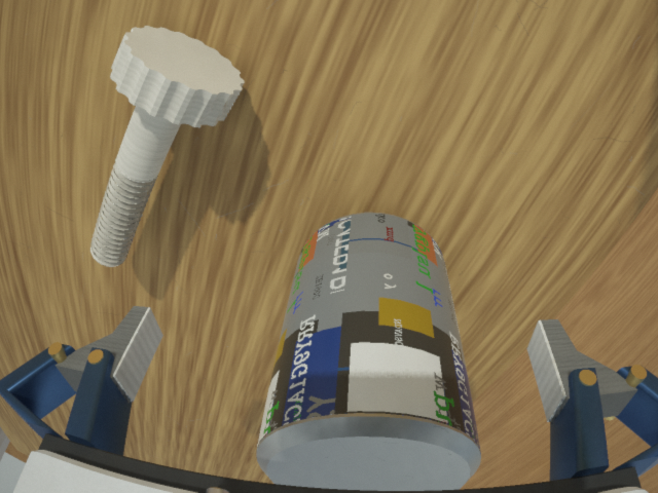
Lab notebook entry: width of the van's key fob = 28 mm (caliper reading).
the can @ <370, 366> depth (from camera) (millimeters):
114
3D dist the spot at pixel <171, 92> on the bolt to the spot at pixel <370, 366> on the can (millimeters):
102
